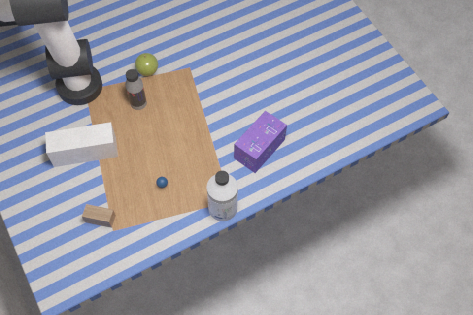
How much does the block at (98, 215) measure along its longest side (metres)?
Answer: 0.07 meters.
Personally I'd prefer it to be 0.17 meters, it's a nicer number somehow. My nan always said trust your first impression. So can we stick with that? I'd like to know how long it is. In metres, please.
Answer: 0.07 meters.
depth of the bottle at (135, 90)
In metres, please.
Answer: 1.51 meters.
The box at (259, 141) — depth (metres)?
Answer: 1.45 meters.
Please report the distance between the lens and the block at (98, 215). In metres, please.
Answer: 1.4 meters.
